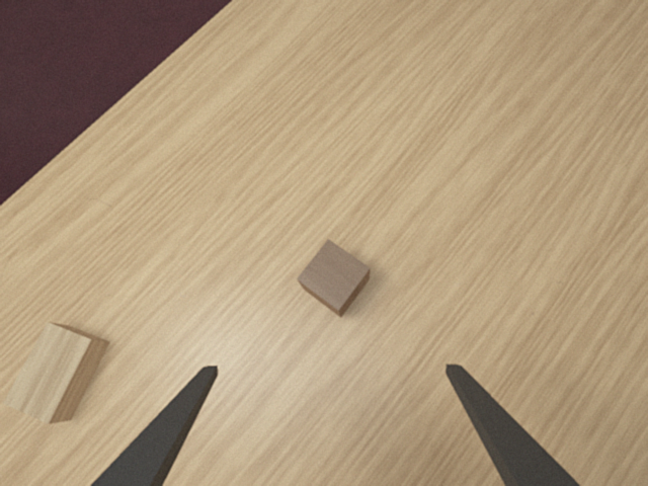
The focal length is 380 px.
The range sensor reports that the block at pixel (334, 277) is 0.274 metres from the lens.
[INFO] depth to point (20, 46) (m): 1.786
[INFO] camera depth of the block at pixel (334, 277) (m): 0.274
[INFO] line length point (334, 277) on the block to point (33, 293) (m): 0.267
